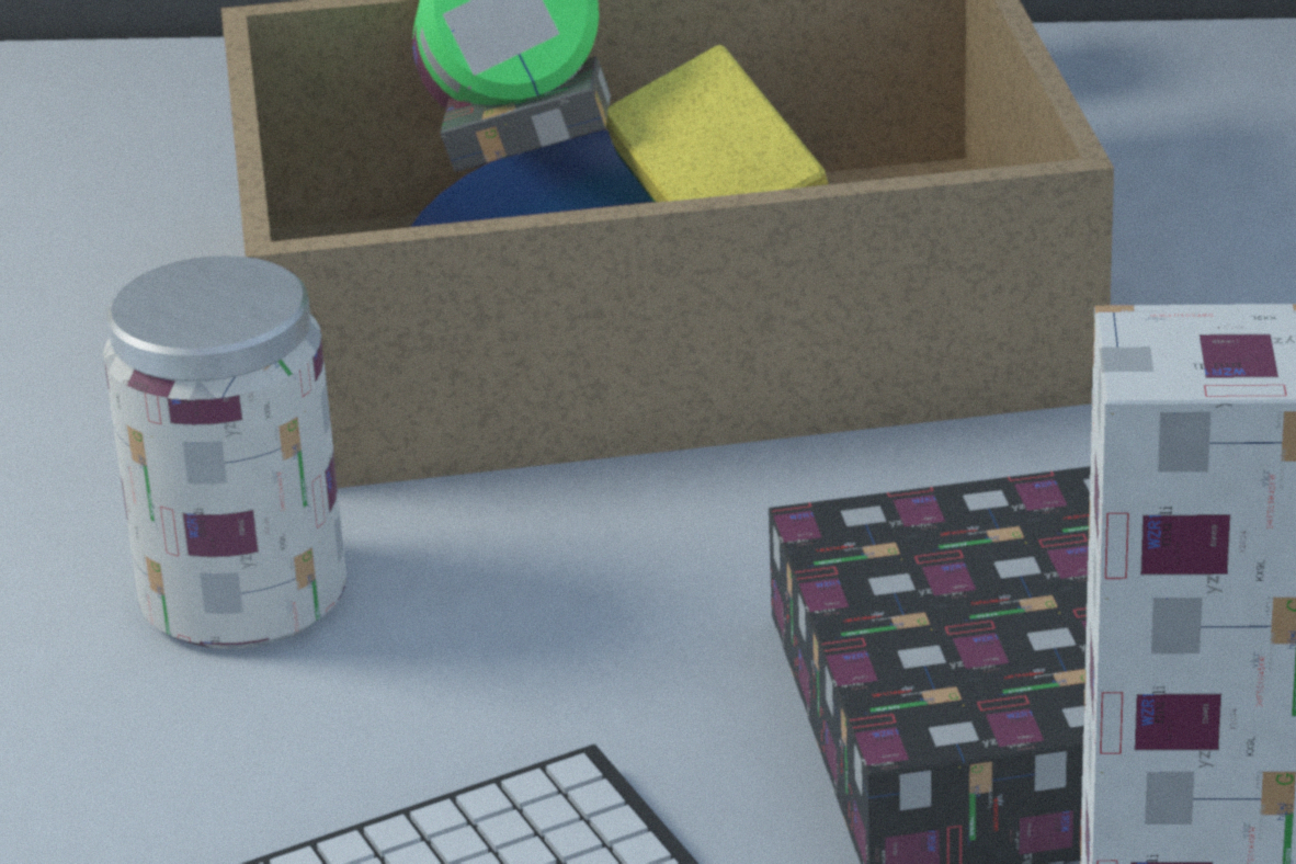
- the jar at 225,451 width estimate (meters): 0.09
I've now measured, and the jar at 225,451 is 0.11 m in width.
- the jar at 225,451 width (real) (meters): 0.11
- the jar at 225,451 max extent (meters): 0.21
